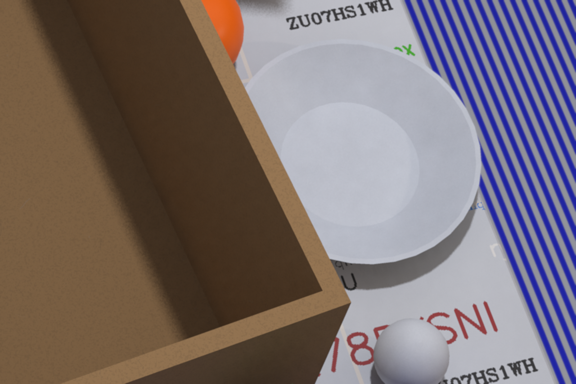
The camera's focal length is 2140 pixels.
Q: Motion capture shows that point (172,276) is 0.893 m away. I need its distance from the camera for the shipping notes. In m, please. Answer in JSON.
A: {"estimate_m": 0.893}
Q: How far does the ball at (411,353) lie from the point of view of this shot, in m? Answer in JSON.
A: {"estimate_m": 0.863}
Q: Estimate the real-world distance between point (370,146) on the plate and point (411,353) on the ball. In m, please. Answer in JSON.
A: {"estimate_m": 0.113}
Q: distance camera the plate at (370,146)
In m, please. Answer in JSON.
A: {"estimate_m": 0.937}
